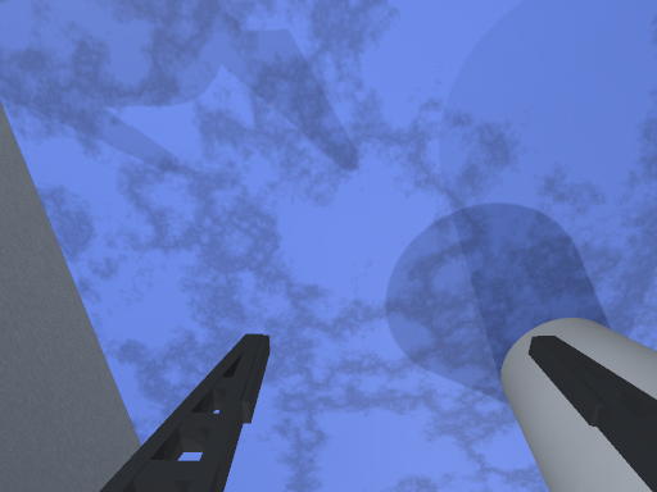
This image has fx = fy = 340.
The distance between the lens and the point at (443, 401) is 19.4 cm.
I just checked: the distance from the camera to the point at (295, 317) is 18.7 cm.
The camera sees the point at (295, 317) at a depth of 18.7 cm.
